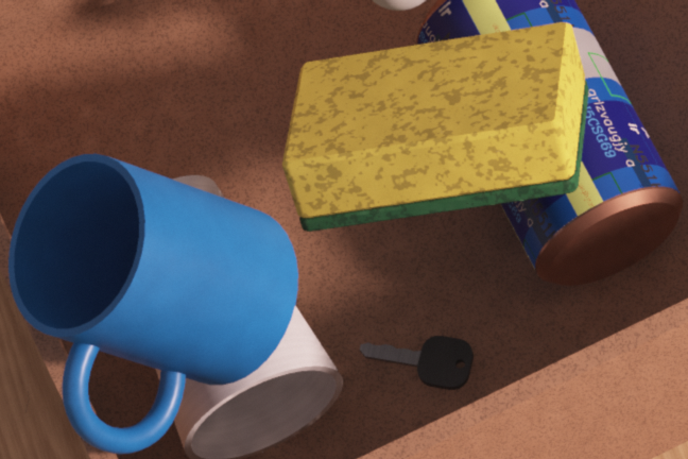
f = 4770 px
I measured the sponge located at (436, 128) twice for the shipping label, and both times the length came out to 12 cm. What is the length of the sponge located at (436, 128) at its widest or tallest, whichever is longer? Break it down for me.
Actual size ≈ 12.0 cm (as stated)
There's nothing to calculate: the length is 12.0 cm.
